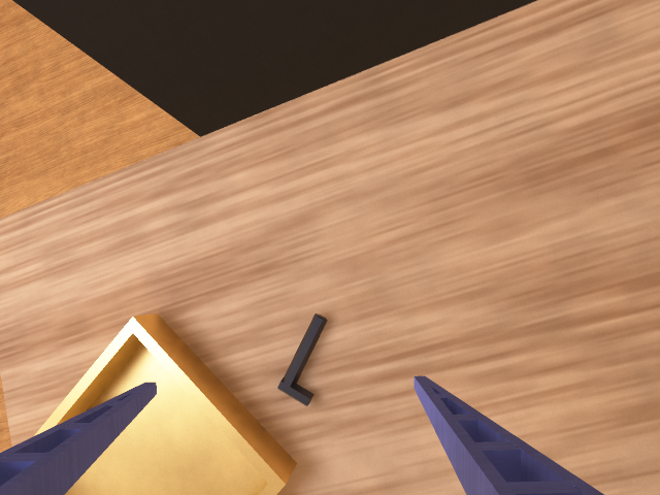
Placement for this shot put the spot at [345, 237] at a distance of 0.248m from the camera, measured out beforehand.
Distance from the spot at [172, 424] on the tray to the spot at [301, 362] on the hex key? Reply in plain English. Straight line: 0.11m.
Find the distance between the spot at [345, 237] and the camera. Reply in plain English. It's 0.248m away.
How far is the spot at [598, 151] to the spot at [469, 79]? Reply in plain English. I get 0.094m.
